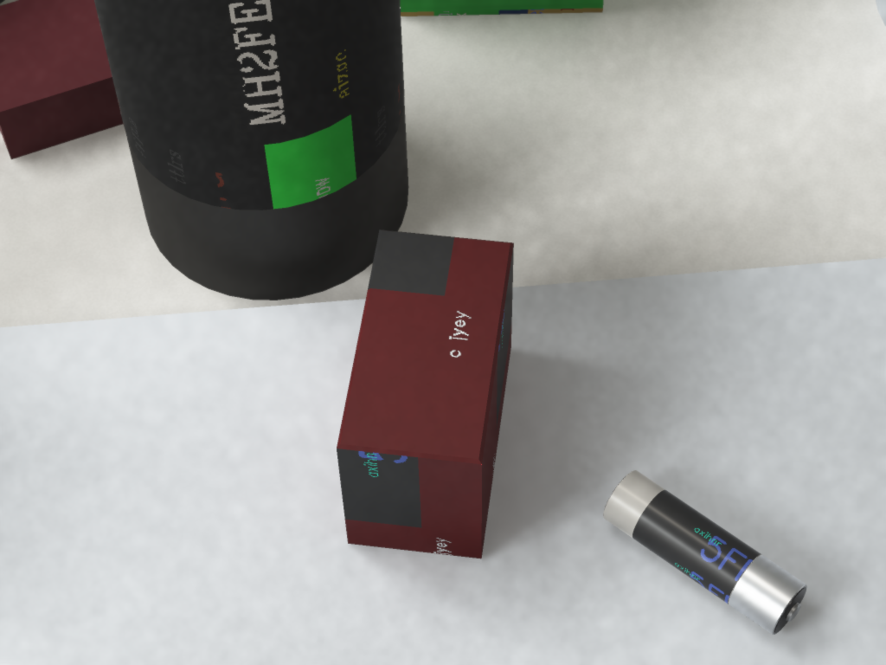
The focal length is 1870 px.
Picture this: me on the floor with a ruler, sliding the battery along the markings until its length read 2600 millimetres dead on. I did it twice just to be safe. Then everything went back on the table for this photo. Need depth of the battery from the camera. Approximately 442 millimetres.
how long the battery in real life About 52 millimetres, going by the photo. Is 2600 millimetres a typo?
